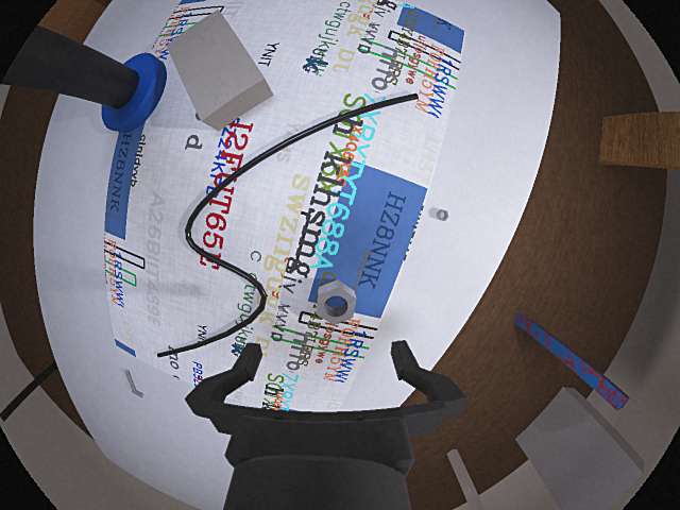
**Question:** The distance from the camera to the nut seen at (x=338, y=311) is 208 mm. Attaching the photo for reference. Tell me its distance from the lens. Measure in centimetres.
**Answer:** 20.8 centimetres

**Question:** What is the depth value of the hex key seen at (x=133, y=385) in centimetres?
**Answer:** 23.3 centimetres

